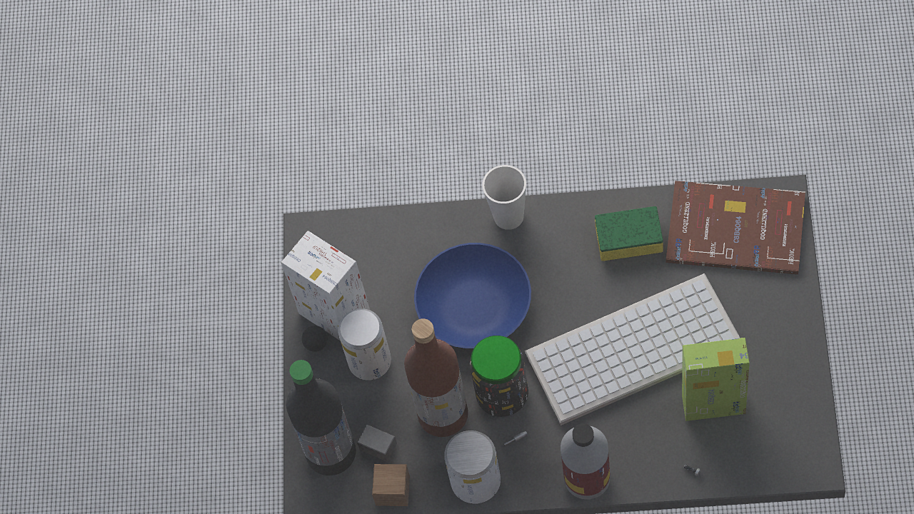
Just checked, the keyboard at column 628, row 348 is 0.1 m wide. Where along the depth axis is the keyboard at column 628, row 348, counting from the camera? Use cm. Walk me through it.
Real span = 10.0 cm (from the question)
Edges: (617, 311), (650, 385)
Apparent span = √((650 - 617)² + (385 - 311)²) = 81 px
Focal length ≈ 2200 px
Depth = focal length × real span / apparent span = 2200 × 10.0 / 81 = 271.6 cm
